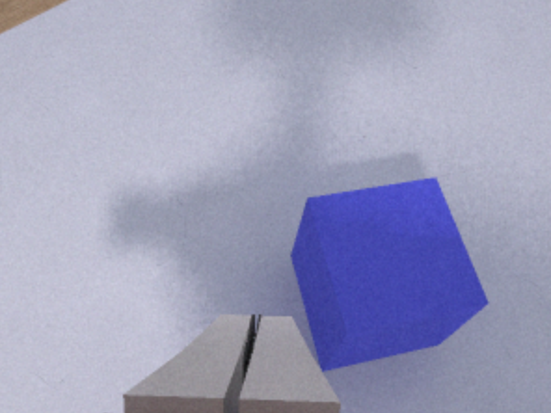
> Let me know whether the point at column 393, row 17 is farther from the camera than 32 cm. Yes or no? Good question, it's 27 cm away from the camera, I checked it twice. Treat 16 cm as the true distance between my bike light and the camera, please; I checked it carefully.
no
